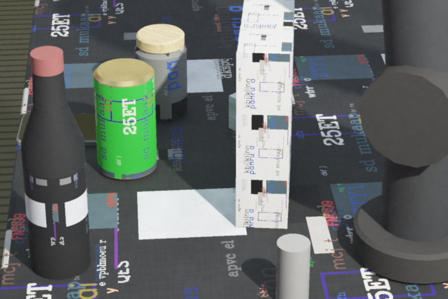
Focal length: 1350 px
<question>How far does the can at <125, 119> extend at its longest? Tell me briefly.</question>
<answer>Estimated 0.13 meters.</answer>
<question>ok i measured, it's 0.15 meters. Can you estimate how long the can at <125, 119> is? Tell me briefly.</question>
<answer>It's 0.15 meters long.</answer>
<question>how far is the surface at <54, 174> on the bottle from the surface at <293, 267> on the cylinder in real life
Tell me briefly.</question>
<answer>It comes to 0.27 meters.</answer>
